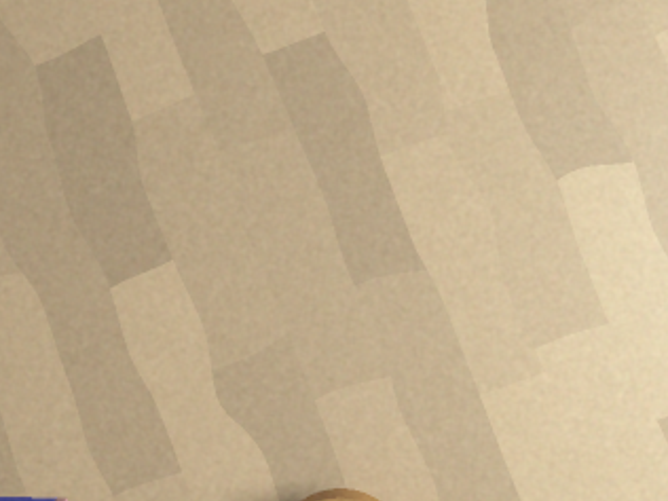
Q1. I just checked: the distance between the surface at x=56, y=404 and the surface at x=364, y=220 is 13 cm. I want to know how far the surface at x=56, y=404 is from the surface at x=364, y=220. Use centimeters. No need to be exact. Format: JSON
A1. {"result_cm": 13}

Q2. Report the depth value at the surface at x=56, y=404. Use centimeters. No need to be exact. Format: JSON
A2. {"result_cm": 37}

